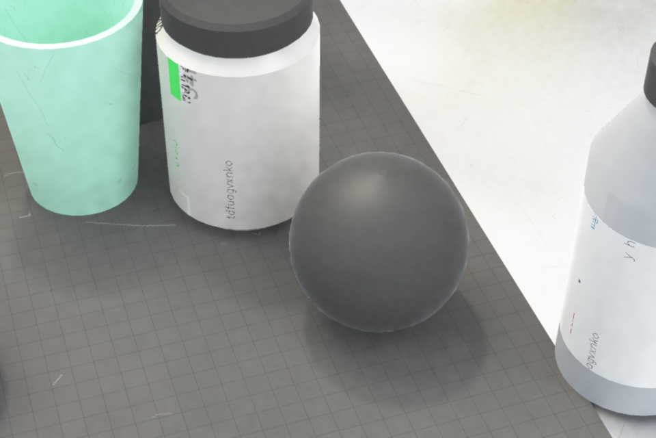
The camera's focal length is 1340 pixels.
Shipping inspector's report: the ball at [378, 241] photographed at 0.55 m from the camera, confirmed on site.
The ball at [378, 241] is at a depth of 0.55 m.
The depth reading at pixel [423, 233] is 0.554 m.
